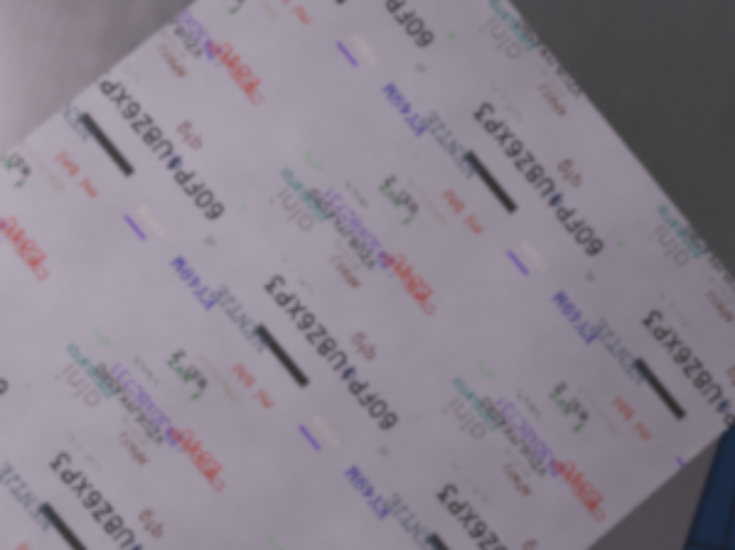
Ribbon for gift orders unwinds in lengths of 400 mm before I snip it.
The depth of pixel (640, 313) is 300 mm.
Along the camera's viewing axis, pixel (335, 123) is 284 mm out.
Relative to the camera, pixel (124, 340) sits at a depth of 285 mm.
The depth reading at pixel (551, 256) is 295 mm.
